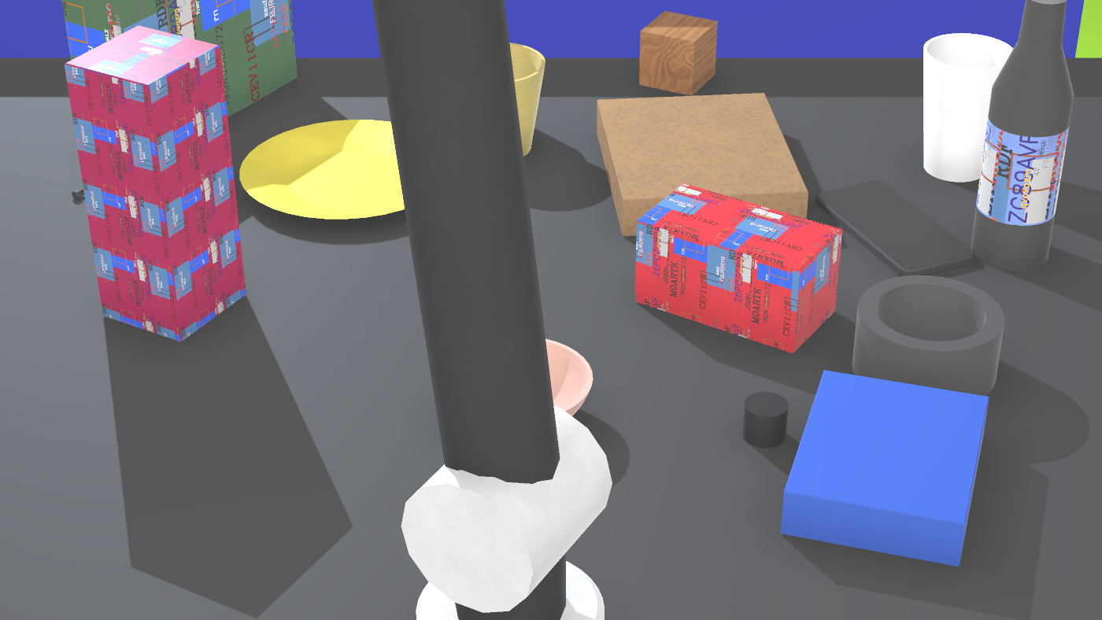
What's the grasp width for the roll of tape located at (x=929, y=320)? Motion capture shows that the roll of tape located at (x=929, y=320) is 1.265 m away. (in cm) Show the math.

Distance = 126.5 cm (from the question)
Edge pixels: (856, 319), (1001, 342)
Span in pixels = √((1001 - 856)² + (342 - 319)²) = 147 px
Focal length ≈ 1840 px
Physical span = distance · span in pixels / focal length = 126.5 · 147 / 1840 = 10.1 cm
